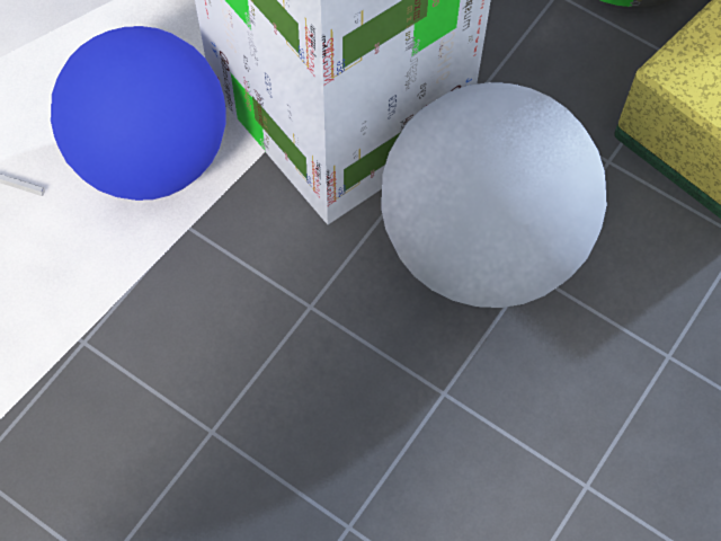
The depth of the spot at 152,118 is 14.7 inches.
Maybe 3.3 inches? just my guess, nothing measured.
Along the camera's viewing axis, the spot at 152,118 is 14.7 inches out.
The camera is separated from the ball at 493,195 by 13.7 inches.
